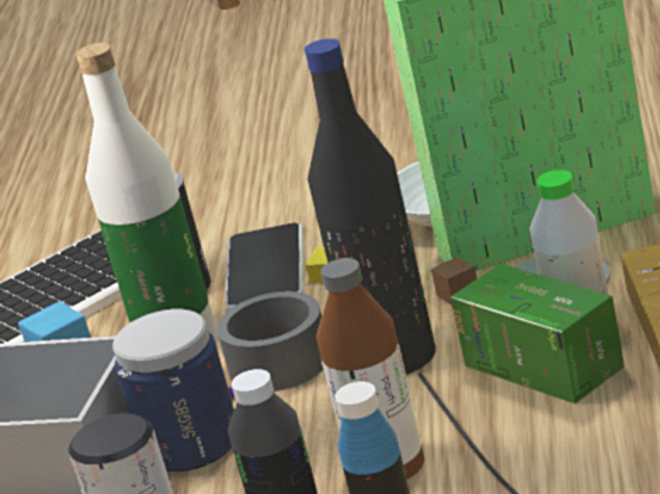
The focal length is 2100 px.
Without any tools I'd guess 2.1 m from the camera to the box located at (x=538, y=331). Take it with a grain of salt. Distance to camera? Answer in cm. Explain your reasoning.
True size ≈ 15.1 cm
Endpoints: (452, 308), (622, 358)
Apparent size = √((622 − 452)² + (358 − 308)²) = 177 px
Depth = focal length × true size / apparent size = 2100 × 15.1 / 177 = 179.2 cm
